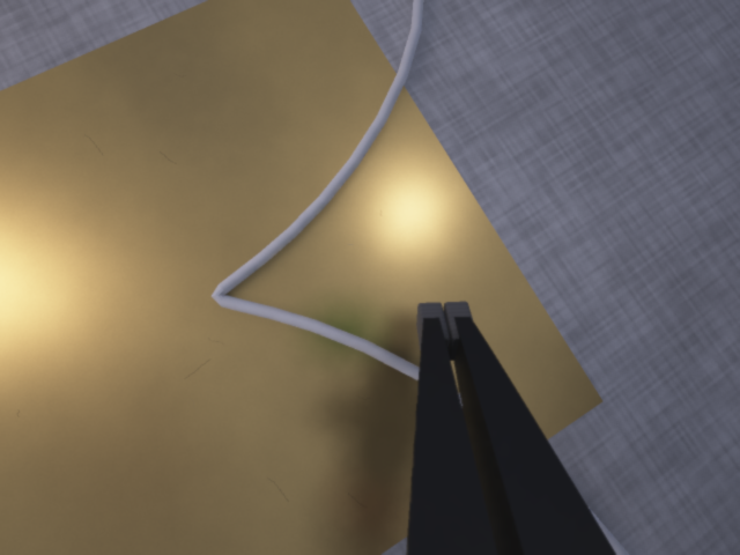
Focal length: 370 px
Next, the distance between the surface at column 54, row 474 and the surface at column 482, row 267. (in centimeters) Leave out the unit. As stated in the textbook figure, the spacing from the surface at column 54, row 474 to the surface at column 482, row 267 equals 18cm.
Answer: 18
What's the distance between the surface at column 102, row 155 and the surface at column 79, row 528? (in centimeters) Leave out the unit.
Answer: 14.1
